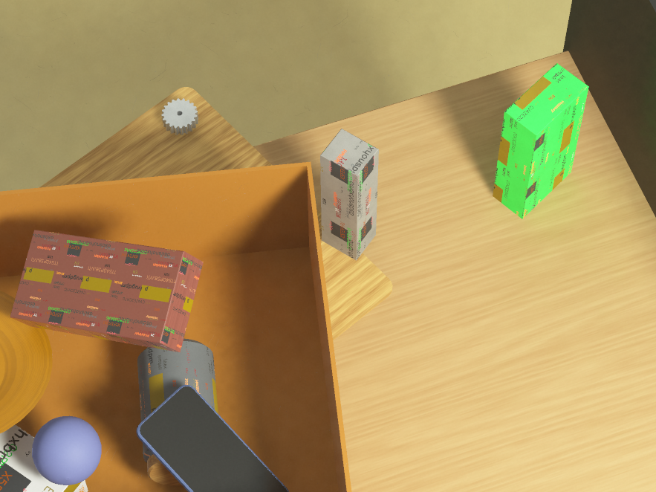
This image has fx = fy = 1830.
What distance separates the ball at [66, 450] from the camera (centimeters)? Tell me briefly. I'd estimate 175 cm.
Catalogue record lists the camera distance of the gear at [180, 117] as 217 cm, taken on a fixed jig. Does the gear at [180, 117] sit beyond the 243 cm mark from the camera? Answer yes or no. no
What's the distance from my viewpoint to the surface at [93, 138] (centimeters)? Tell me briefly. 310 cm from the camera.
